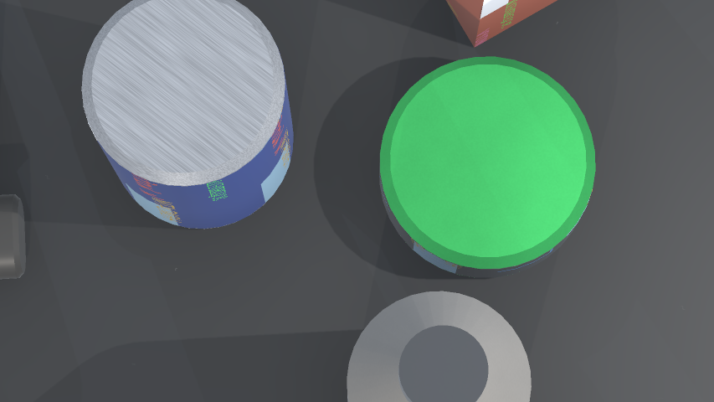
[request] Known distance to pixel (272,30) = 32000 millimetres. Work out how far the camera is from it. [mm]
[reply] About 974 millimetres, going by the photo. Is 32000 millimetres a typo?
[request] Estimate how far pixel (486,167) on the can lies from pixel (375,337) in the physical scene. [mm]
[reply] 122 millimetres.
